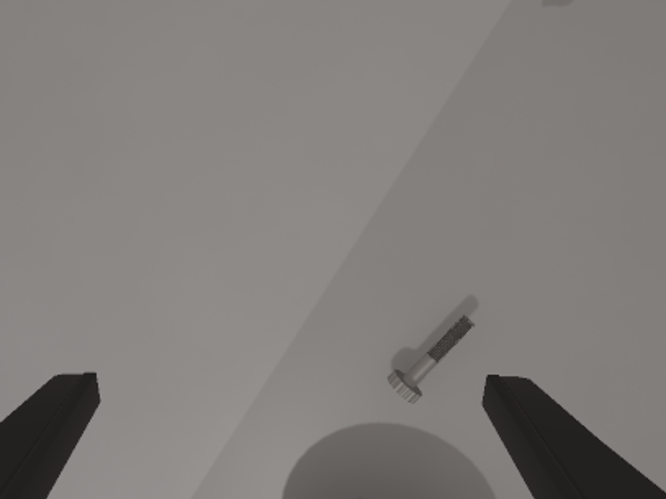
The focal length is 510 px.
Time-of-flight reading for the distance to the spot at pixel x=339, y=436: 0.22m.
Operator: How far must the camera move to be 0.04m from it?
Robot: 0.18m.
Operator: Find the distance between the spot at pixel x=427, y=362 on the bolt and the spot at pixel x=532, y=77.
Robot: 0.114m.
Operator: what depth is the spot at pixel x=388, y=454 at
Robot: 0.219m.
